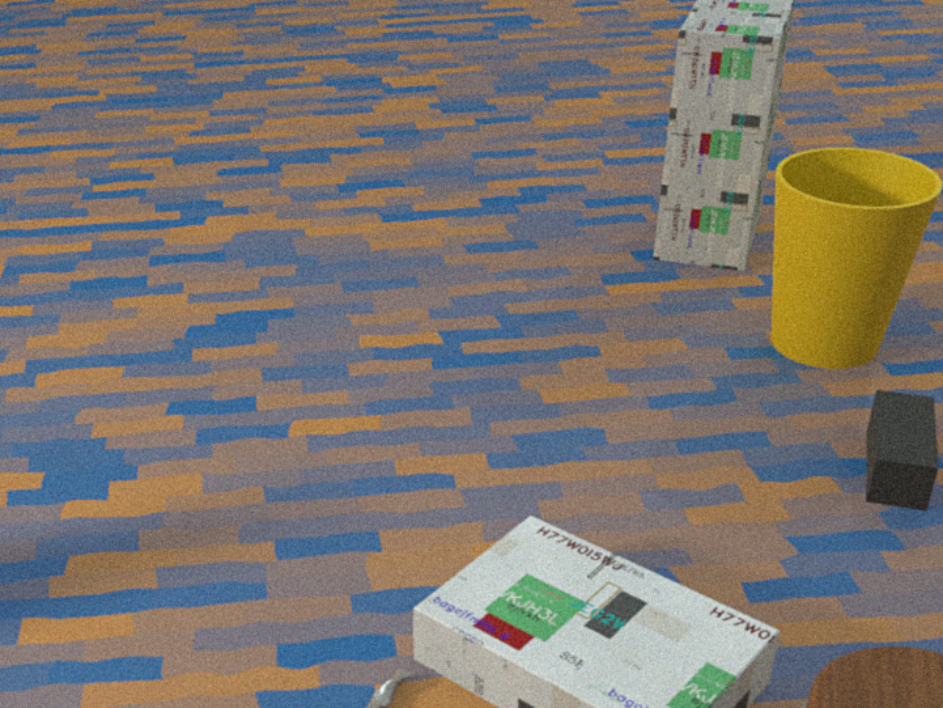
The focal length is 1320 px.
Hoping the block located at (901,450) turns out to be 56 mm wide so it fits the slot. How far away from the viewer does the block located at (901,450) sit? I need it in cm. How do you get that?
Physical span ≈ 3.4 cm
Endpoints: (868, 446), (936, 454)
Apparent span = √((936 − 868)² + (454 − 446)²) = 68 px
Distance = focal length × physical span / apparent span = 1320 × 3.4 / 68 = 66.0 cm
